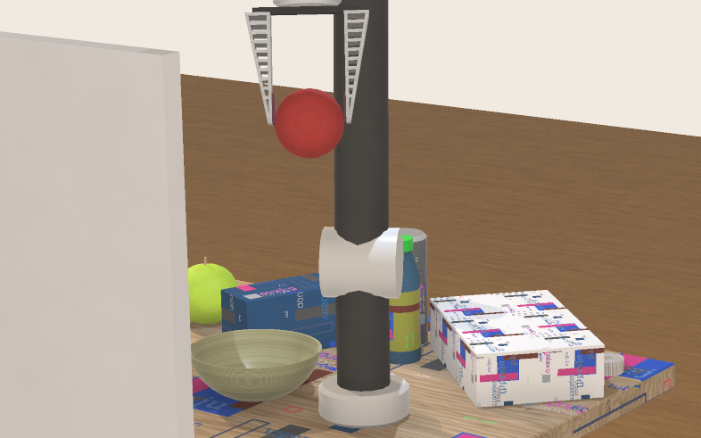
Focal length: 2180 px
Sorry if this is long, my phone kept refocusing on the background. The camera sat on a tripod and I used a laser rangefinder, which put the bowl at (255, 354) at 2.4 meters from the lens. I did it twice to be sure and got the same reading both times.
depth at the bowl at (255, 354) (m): 2.4
